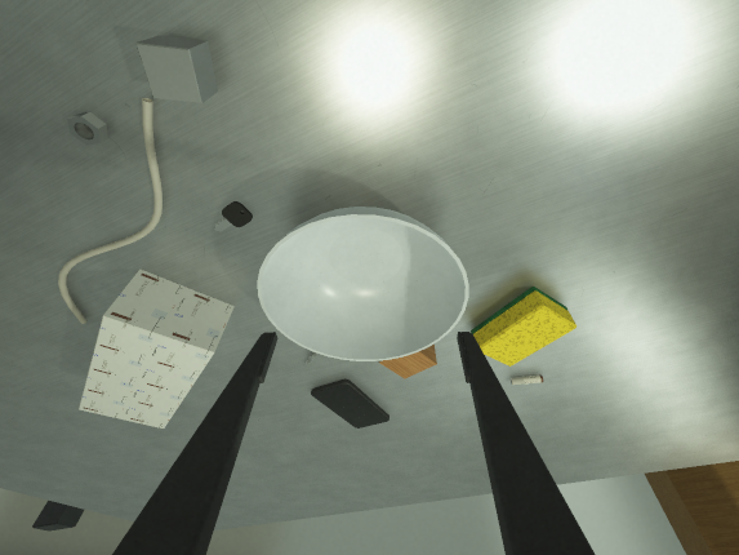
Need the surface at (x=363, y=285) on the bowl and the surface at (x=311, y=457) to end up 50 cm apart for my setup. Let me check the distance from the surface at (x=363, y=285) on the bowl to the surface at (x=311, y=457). 51.6 cm
